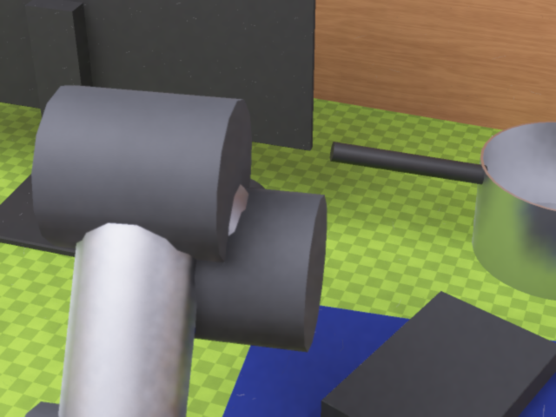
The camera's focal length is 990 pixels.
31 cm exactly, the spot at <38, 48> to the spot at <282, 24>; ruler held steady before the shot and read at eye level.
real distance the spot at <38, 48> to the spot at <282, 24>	31 cm
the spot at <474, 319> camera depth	114 cm
